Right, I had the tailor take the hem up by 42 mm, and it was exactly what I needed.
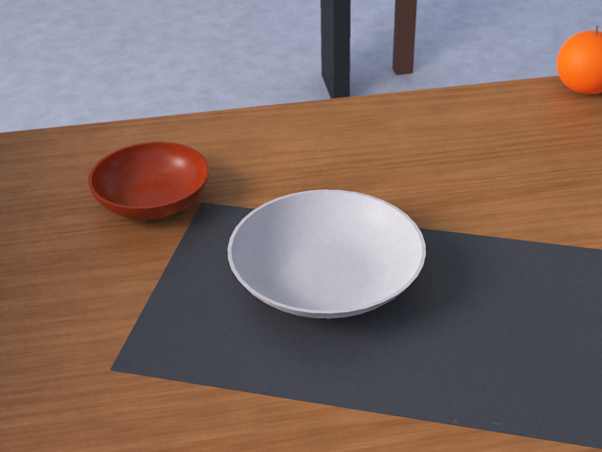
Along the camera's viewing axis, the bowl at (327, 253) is 772 mm out.
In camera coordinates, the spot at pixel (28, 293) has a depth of 746 mm.
